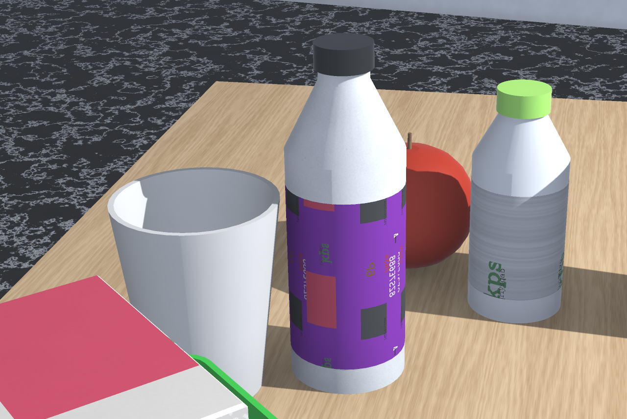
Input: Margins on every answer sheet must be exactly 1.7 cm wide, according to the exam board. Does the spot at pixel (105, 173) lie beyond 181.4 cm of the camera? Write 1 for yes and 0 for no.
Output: 1
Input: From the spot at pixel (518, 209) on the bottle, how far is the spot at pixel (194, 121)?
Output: 42.8 cm
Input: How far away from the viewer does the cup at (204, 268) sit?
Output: 57.2 cm
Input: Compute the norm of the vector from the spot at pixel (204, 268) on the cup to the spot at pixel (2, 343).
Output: 29.1 cm
